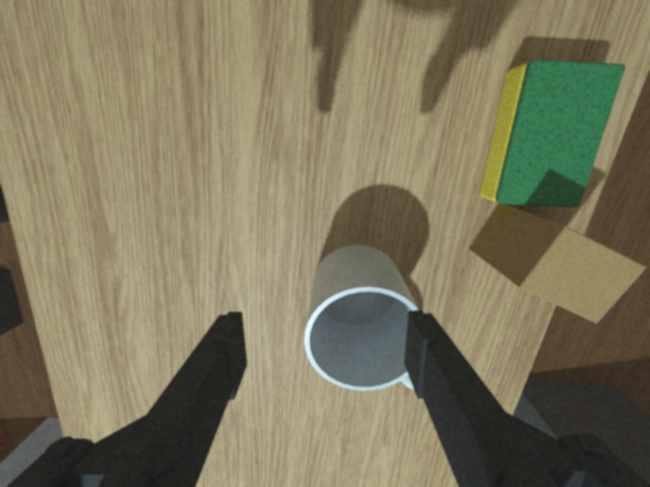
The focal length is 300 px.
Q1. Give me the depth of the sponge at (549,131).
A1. About 205 mm.

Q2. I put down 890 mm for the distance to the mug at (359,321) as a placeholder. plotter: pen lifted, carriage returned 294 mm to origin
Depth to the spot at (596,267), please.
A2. About 187 mm.

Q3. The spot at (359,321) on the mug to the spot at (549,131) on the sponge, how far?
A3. About 211 mm.

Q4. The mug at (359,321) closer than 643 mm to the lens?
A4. Yes.

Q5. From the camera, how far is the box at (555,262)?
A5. About 187 mm.

